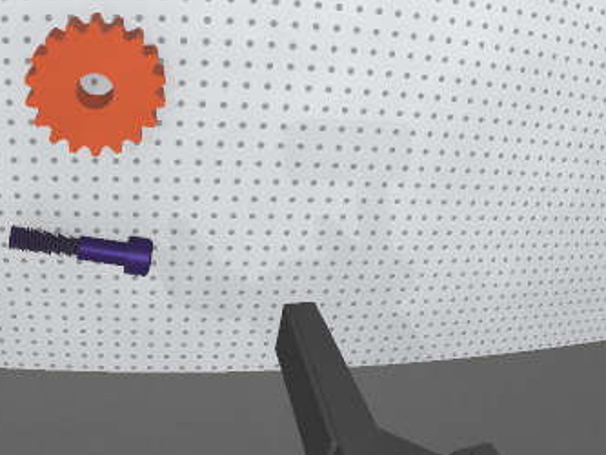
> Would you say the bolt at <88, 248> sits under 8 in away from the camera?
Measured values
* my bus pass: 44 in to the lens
No.
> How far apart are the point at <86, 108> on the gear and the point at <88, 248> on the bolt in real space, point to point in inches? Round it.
3 in.
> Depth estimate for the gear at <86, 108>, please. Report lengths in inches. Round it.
9 in.
